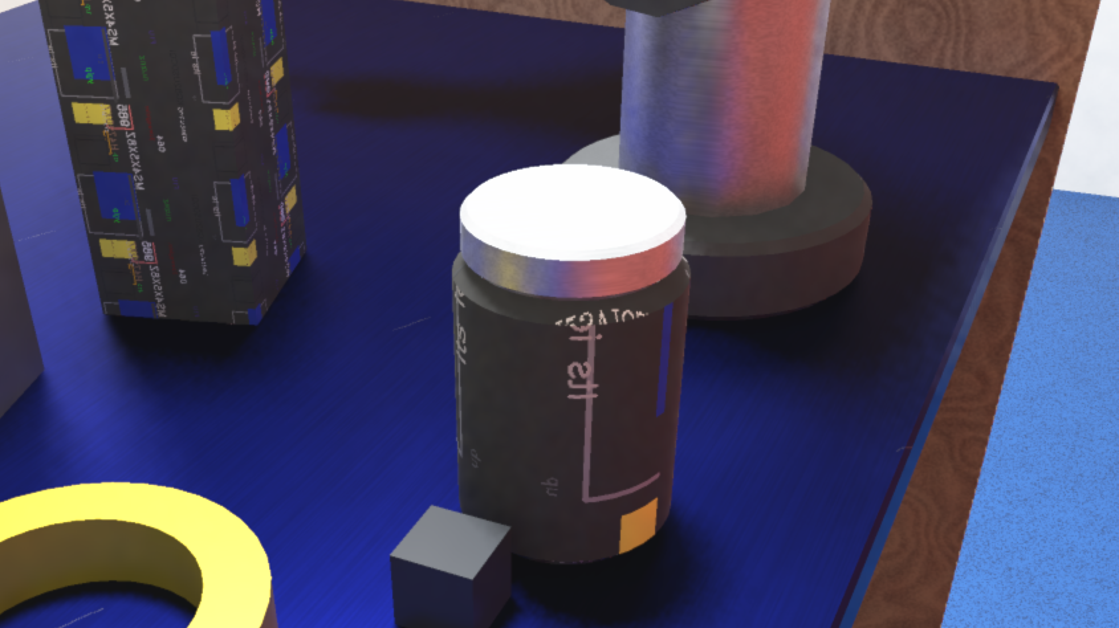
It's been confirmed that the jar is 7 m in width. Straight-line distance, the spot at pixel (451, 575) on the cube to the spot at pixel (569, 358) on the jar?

7 cm

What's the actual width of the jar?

That 7 m doesn't fit this picture. I'd estimate 7 cm.

